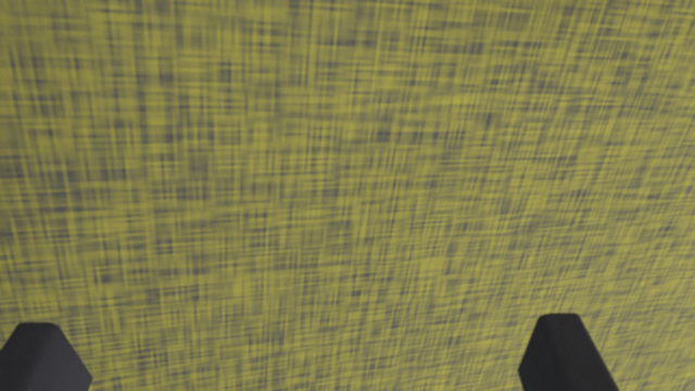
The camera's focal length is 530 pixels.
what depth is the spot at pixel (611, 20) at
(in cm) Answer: 17.5
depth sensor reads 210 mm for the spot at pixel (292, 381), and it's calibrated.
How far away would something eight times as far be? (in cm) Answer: 168
